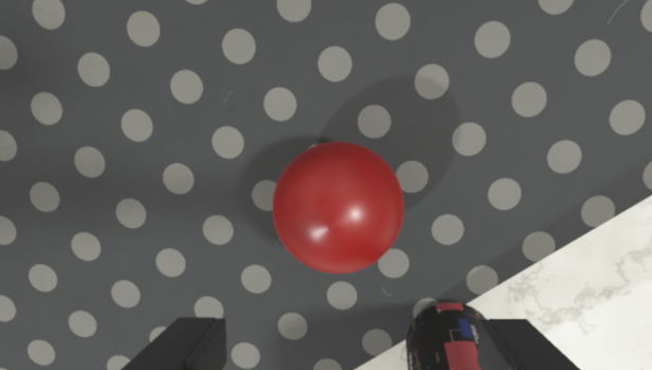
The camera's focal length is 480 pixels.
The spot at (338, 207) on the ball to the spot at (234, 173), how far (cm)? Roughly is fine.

9

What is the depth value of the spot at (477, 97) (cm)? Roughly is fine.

26

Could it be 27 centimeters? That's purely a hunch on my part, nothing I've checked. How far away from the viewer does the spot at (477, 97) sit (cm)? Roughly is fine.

26

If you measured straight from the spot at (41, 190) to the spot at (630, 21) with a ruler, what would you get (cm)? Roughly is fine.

34

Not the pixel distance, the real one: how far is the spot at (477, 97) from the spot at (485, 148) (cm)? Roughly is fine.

3

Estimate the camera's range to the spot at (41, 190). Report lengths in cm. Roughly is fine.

30

